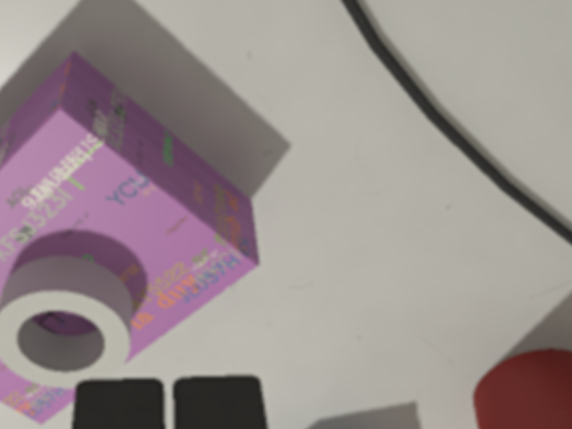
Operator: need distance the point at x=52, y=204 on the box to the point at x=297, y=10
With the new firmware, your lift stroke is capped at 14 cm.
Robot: 10.7 cm.
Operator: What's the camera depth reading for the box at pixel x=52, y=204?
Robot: 25.4 cm.
